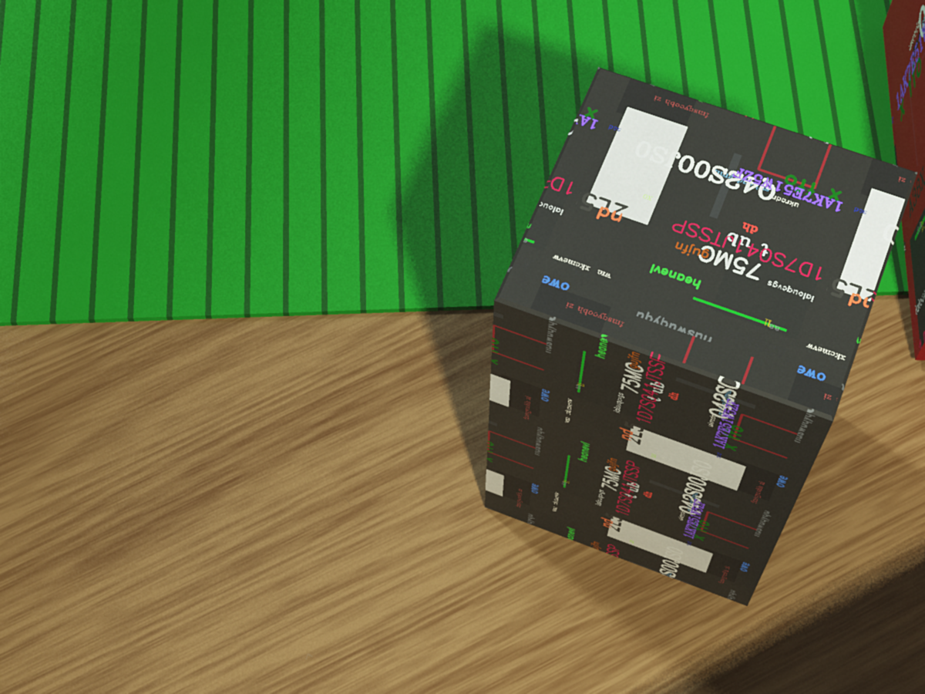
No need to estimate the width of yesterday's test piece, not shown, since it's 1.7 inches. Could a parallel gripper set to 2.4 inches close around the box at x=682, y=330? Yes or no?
no
